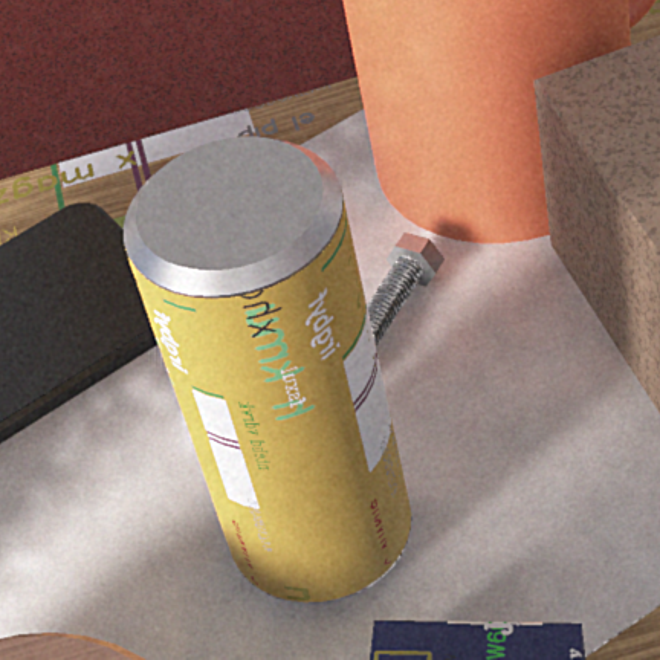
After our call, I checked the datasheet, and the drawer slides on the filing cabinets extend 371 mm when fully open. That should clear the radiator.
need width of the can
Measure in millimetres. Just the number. 51
